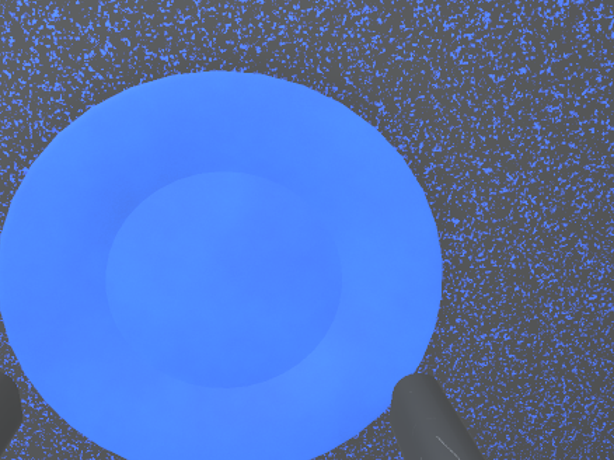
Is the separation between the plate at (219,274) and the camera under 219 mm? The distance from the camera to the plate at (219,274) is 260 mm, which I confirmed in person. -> No
